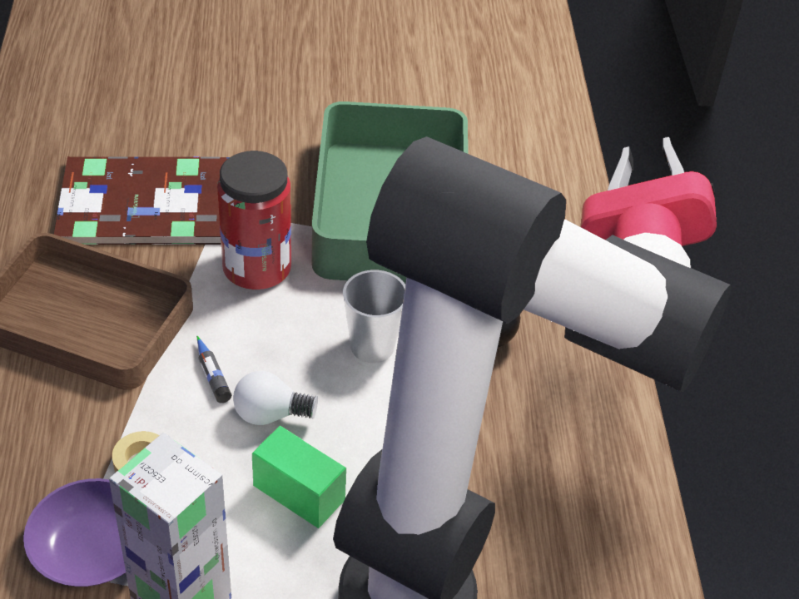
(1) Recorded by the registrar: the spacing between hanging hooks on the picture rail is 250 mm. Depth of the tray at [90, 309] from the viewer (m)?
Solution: around 1.5 m
